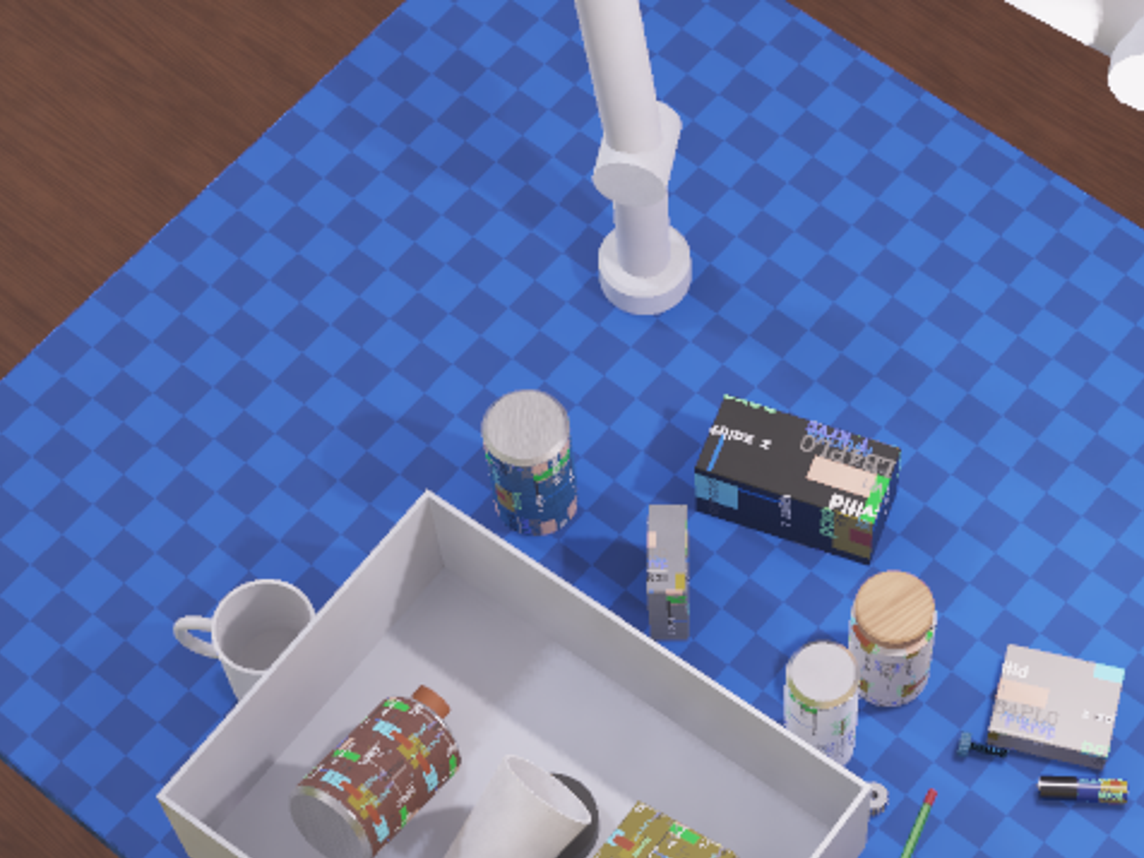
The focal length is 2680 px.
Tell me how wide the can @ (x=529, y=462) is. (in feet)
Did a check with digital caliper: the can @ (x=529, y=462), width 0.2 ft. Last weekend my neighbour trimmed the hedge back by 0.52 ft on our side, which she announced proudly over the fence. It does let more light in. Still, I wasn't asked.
The answer is 0.2 ft.
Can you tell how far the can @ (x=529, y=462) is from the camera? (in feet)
Depth: 6.3 ft.
